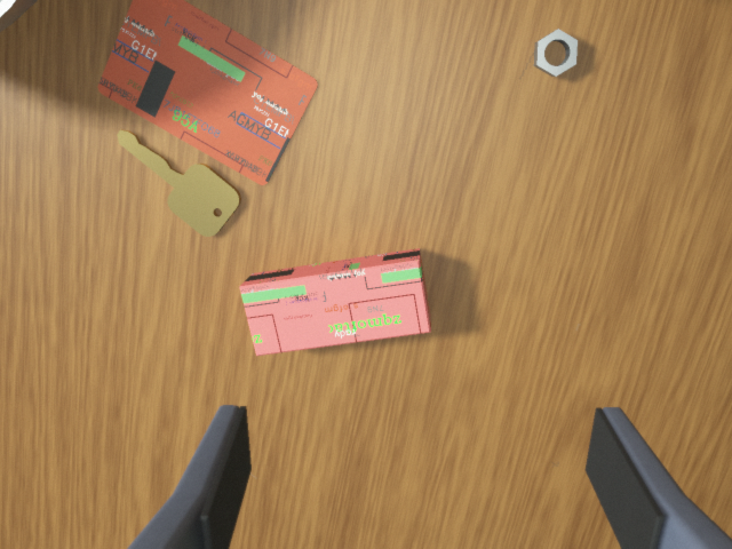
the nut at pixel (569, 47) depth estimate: 25 cm
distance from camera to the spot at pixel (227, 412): 12.7 cm
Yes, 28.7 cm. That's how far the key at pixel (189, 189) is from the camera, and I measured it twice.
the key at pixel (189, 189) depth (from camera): 28.7 cm
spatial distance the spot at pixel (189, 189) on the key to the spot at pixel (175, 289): 5.2 cm
